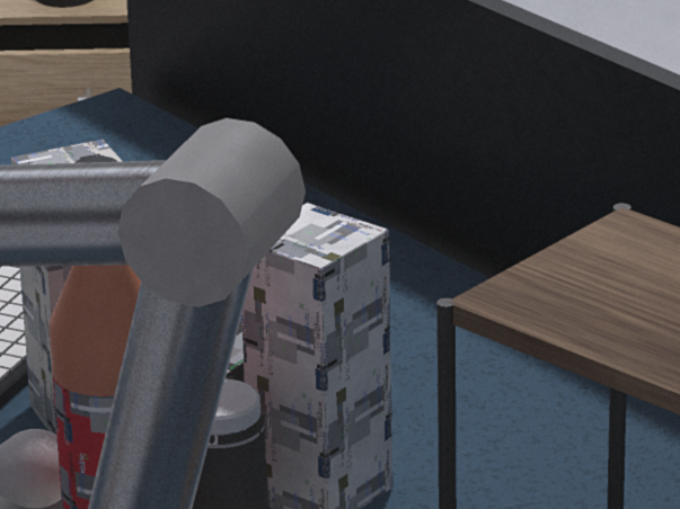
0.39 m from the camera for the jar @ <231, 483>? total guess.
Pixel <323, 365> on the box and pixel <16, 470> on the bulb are 0.24 m apart.
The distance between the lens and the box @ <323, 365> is 2.18 m.
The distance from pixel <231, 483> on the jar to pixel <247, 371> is 0.1 m.
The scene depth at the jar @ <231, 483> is 2.17 m.
